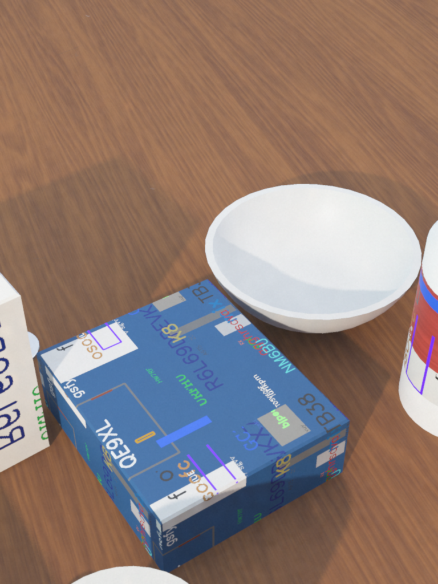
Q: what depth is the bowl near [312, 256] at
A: It's roughly 40.2 centimetres from the lens.
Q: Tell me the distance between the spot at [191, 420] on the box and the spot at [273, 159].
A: It comes to 20.4 centimetres.
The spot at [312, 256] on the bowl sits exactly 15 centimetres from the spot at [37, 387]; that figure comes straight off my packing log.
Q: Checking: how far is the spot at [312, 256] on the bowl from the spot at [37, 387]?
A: 15 centimetres
